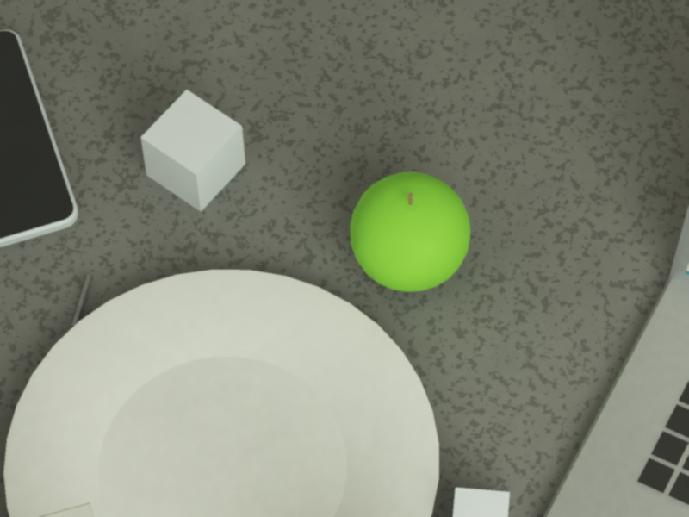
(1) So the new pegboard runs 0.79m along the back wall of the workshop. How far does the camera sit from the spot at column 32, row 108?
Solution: 1.59m
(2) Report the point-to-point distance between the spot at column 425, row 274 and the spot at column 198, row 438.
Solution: 0.16m
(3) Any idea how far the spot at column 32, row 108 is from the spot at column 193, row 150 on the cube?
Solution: 0.12m
